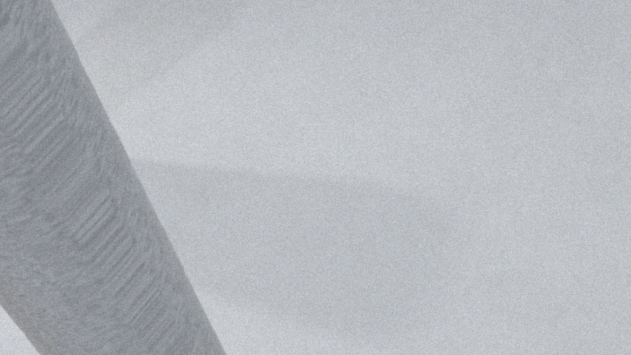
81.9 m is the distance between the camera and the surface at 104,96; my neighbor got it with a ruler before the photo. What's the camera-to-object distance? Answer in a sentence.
Roughly 81.9 centimeters. The 81.9 m figure must have the wrong number or unit.
